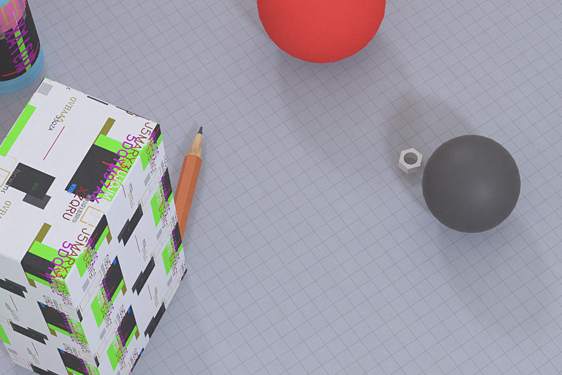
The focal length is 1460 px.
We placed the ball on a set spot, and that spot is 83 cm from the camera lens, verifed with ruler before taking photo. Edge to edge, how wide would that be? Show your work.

Distance from the camera ≈ 83.0 cm (your figure)
Opposite edges: (422, 176), (519, 190)
Span in pixels = sqrt((519 - 422)^2 + (190 - 176)^2) = 98 px
Physical span = distance from the camera * span in pixels / focal length = 83.0 * 98 / 1460 = 5.6 cm
